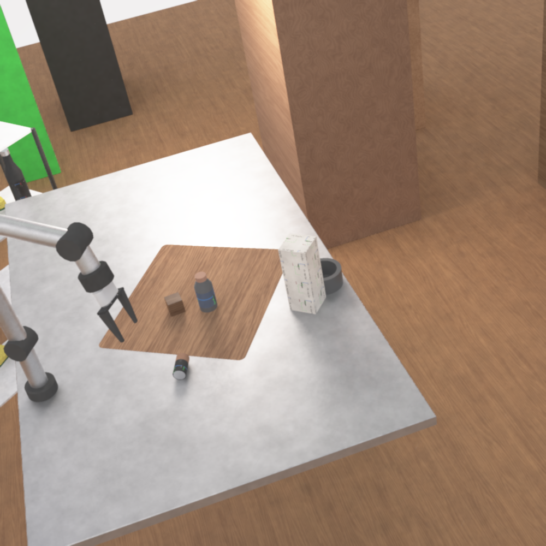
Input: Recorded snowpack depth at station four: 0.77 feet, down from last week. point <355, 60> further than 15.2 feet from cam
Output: no
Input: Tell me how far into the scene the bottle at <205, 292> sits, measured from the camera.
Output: That's 7.1 feet.
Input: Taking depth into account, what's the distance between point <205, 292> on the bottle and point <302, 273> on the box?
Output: roughly 0.9 feet
